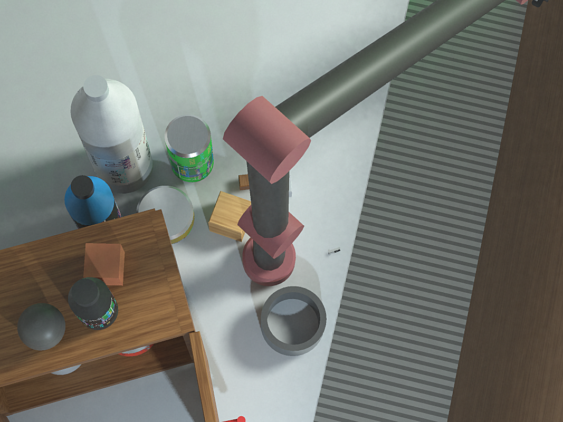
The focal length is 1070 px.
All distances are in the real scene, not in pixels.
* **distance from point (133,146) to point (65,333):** 0.29 m
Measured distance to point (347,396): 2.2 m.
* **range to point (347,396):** 2.2 m
